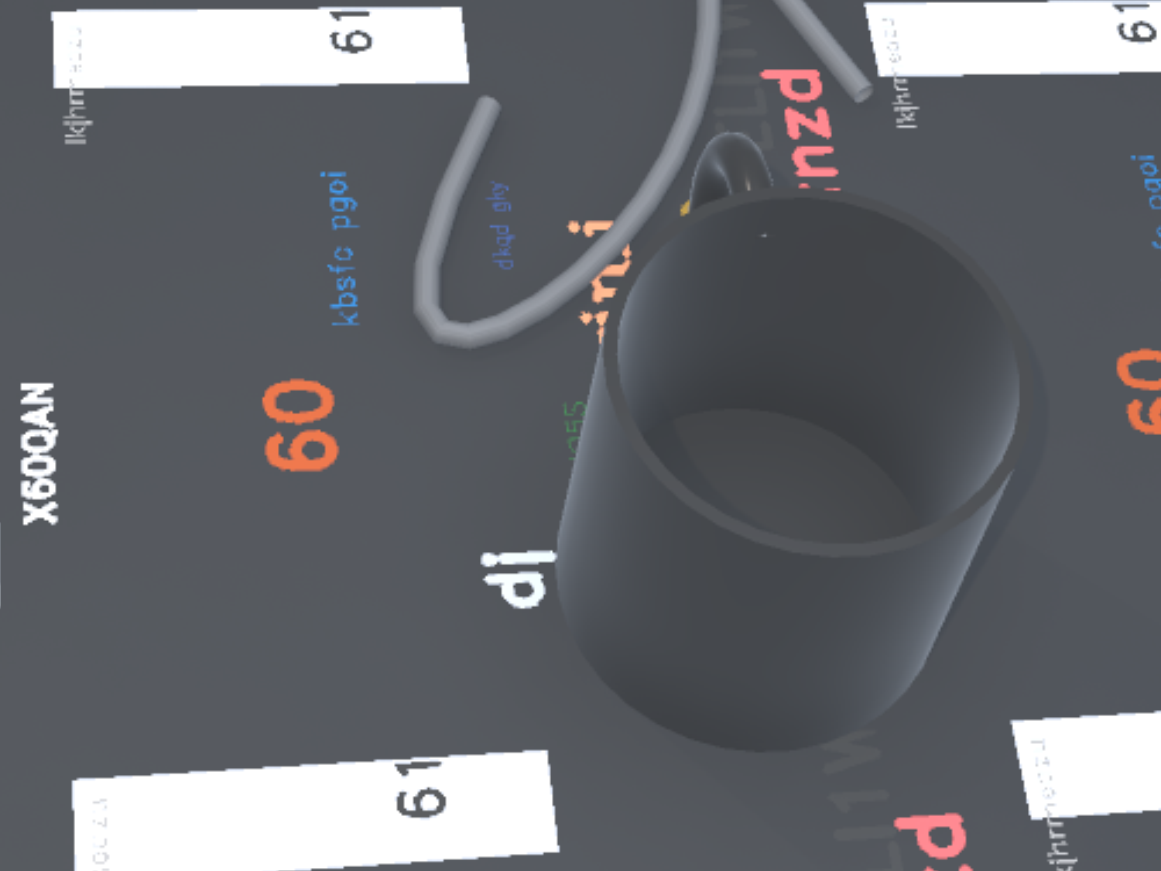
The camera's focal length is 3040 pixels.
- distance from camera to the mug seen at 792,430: 73.1 centimetres
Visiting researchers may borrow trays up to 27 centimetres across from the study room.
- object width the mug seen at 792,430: 8.8 centimetres
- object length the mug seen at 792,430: 12.8 centimetres
